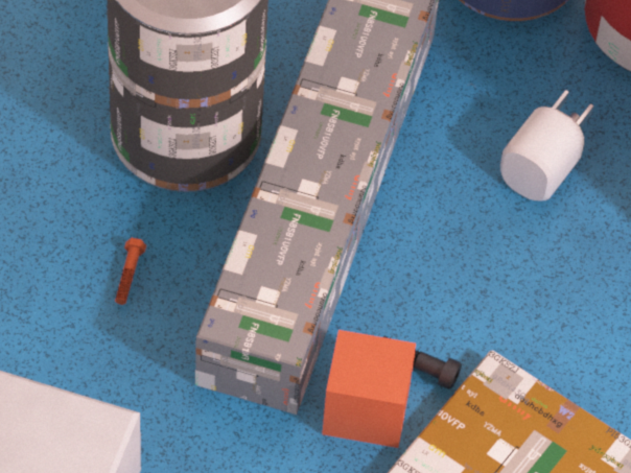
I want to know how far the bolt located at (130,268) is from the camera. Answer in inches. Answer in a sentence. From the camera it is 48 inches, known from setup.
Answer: The bolt located at (130,268) is at a depth of 48 inches.
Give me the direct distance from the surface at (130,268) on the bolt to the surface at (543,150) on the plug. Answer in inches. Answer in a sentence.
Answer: Measured in 3D, the distance from the surface at (130,268) on the bolt to the surface at (543,150) on the plug is 7.3 inches.
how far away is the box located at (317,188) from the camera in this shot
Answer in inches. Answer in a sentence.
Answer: The camera sees the box located at (317,188) at a depth of 47.4 inches.
